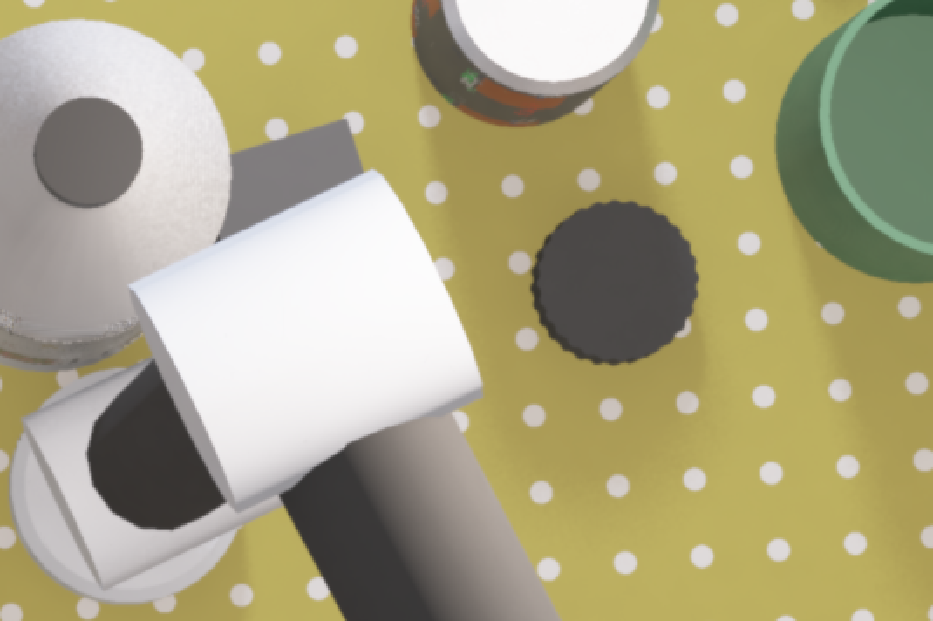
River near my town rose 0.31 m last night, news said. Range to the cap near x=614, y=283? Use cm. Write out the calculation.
Real size ≈ 5.0 cm
Edges: (548, 329), (681, 236)
Size in pixels = sqrt((681 - 548)^2 + (329 - 236)^2) = 162 px
Focal length ≈ 8720 px
Distance from the camera = focal length * real size / size in pixels = 8720 * 5.0 / 162 = 269.1 cm
